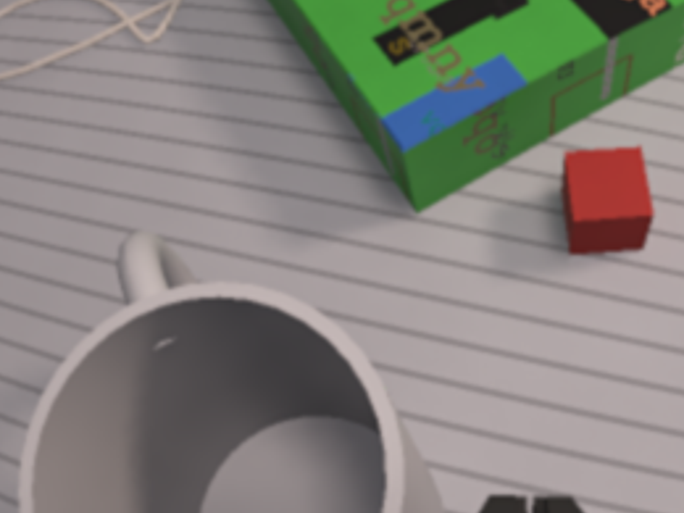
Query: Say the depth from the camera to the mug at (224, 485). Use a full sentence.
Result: The distance from the camera to the mug at (224, 485) is 0.234 m.
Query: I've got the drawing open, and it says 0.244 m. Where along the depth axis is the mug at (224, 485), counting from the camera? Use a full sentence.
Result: Relative to the camera, the mug at (224, 485) sits at a depth of 0.244 m.
